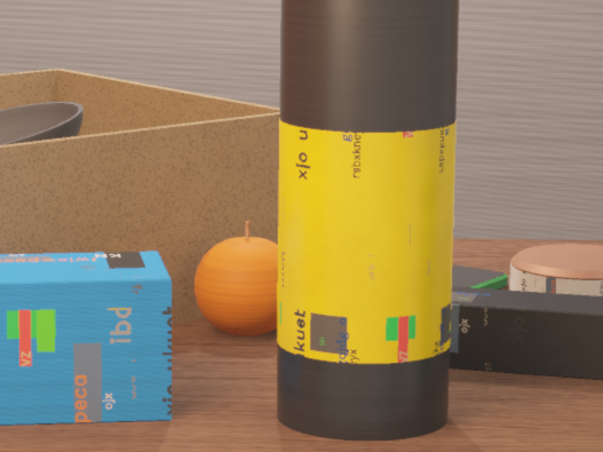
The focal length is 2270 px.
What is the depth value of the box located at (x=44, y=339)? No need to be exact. 114 centimeters
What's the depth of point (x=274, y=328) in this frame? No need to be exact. 133 centimeters
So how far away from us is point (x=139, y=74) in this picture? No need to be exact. 188 centimeters
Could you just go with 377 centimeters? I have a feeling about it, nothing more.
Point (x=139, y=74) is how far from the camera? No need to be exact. 188 centimeters
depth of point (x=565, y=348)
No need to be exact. 125 centimeters
